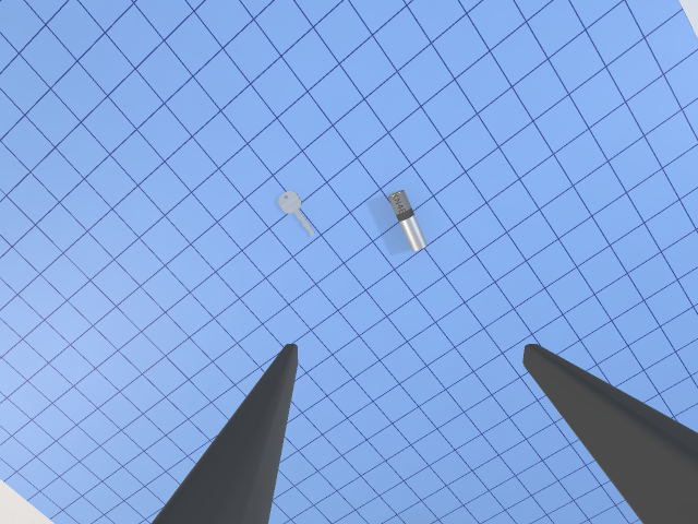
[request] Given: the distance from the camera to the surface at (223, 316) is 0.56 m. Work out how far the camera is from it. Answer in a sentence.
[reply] The surface at (223, 316) sits 0.56 m from the camera.
